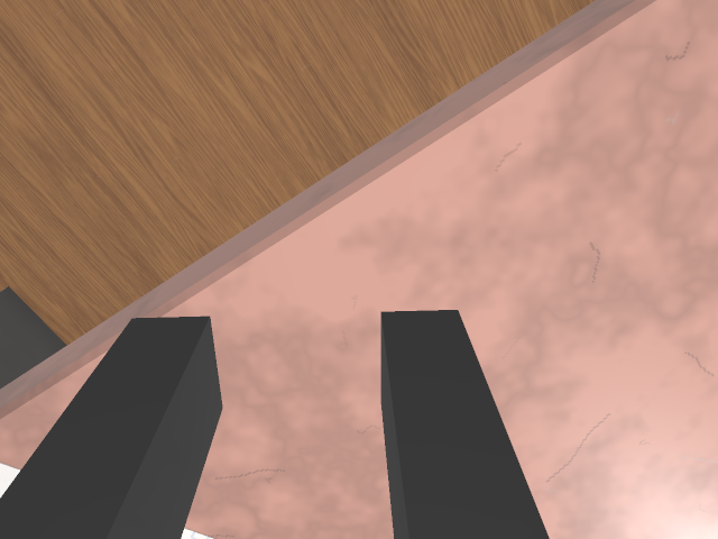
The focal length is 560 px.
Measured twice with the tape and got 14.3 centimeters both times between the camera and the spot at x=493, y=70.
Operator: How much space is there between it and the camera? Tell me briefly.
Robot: 14.3 centimeters from the camera.
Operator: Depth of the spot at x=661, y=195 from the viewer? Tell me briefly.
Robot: 13.2 centimeters from the camera.
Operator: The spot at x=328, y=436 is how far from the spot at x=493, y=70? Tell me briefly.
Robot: Straight line: 10.7 centimeters.
